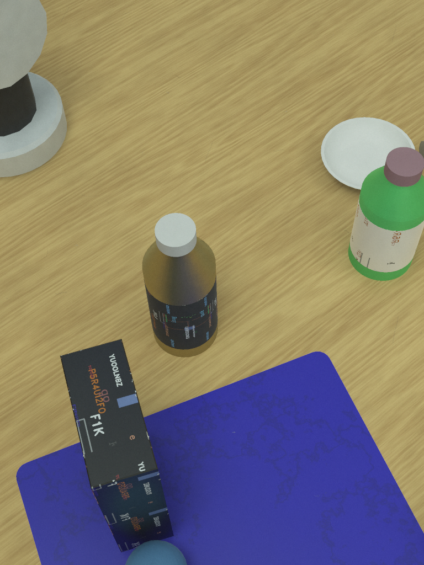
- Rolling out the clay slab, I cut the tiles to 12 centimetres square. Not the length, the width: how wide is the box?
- Around 4.2 centimetres.
